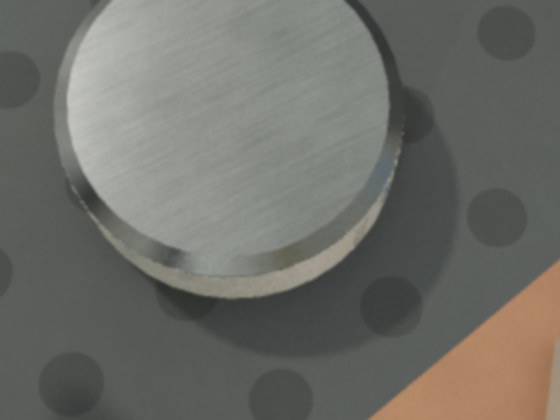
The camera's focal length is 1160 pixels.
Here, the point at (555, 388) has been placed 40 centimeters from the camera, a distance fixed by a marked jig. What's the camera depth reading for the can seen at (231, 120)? 39 centimeters
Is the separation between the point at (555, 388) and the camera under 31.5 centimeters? no
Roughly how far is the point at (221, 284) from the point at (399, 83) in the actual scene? 9.2 centimeters
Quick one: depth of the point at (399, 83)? 39.7 centimeters
